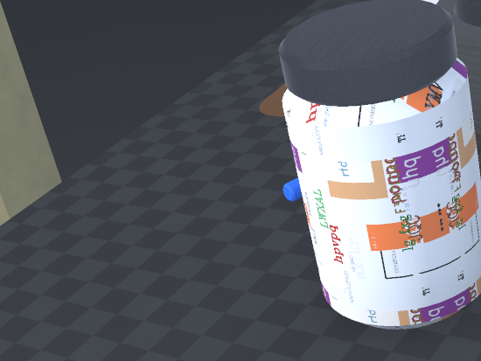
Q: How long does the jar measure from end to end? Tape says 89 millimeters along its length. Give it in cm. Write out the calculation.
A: Physical size = 8.9 cm (given)
So the length is 8.9 cm.
